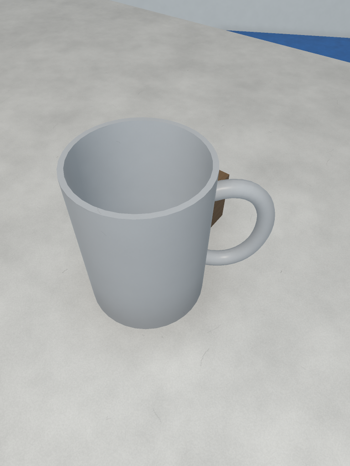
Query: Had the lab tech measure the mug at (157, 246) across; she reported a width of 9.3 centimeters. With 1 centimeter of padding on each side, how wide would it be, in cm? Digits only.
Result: 11.3
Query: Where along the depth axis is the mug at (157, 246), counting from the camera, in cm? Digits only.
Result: 15.3
